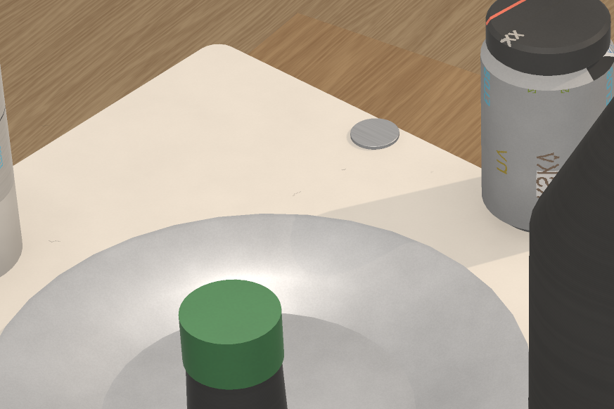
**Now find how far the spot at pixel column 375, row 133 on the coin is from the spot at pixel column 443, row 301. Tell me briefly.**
I'd say 0.5 ft.

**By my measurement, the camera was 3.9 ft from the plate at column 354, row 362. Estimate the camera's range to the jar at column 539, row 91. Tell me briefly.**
That's 4 ft.

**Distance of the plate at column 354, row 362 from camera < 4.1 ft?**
Yes

